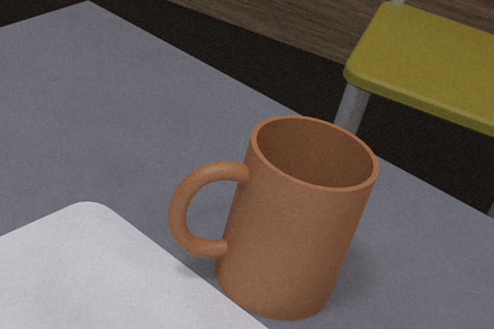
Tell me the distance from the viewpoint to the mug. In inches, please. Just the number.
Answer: 17.2
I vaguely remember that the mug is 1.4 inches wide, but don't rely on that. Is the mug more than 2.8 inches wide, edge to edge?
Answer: Yes.
